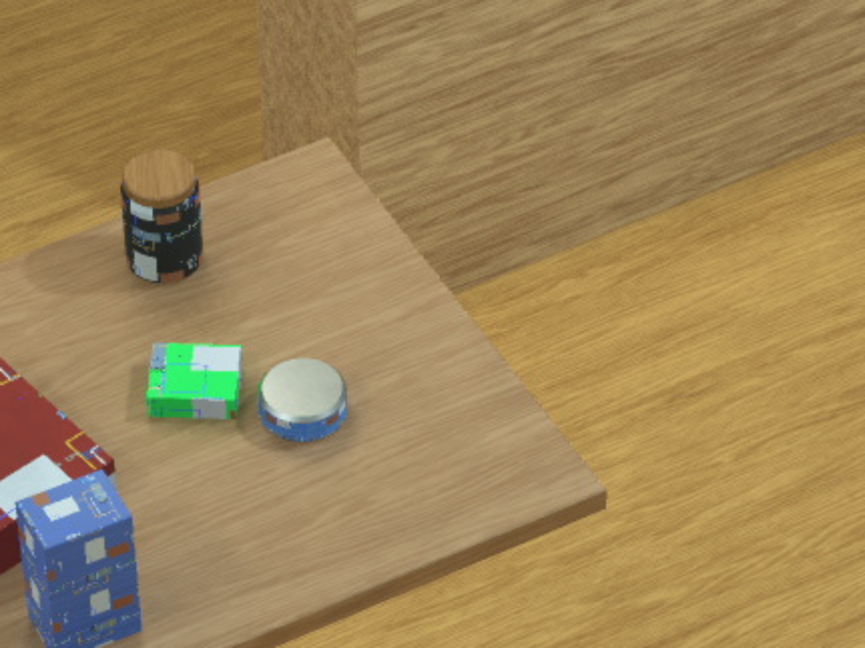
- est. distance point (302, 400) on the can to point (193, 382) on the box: 0.4 ft
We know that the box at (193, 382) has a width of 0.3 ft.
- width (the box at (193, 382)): 0.3 ft
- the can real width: 0.3 ft
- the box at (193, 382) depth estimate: 13.6 ft
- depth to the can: 13.5 ft
